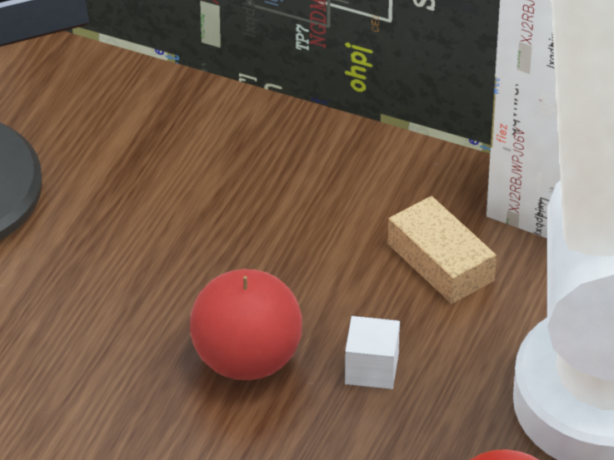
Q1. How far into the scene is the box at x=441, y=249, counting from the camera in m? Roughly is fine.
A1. 1.9 m

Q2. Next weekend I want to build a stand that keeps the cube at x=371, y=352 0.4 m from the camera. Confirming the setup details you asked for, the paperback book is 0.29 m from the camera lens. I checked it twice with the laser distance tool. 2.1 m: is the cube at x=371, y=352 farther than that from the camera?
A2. no

